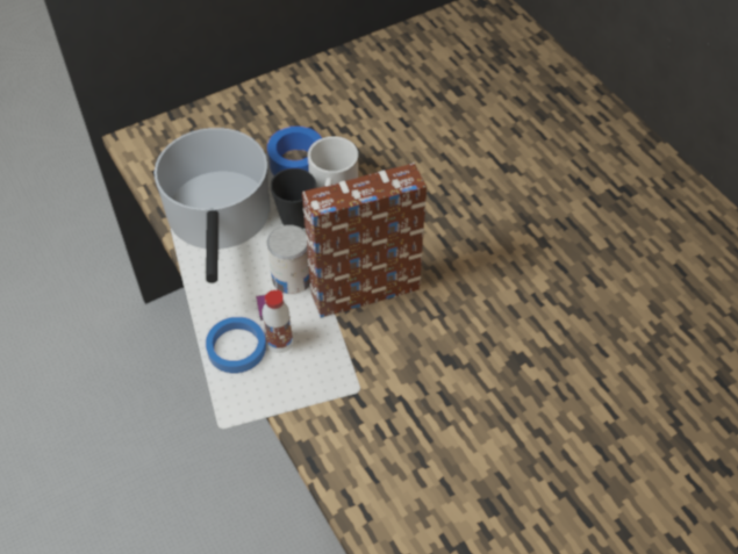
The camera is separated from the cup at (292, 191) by 1.78 meters.
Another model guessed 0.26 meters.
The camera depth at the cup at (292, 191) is 1.78 meters.
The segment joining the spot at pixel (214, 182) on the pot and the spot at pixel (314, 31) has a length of 0.51 meters.
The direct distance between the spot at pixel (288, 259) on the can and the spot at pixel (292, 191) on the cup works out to 0.22 meters.
